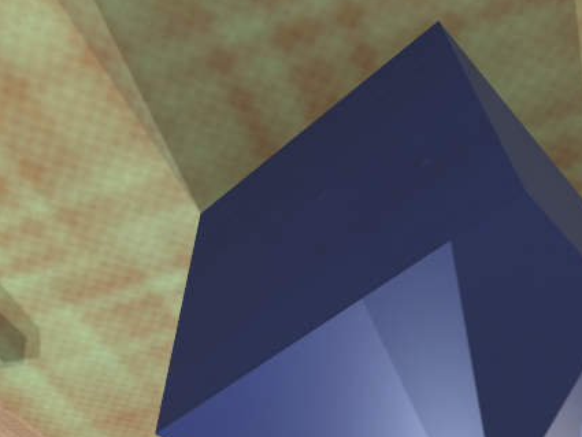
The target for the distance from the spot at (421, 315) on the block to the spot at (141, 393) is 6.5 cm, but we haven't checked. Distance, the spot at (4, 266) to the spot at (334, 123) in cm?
About 5.3 cm
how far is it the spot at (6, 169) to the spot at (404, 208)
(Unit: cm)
About 5.5 cm
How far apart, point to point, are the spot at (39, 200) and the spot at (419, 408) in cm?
About 5.6 cm
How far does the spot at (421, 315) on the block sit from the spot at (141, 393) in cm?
About 7.4 cm
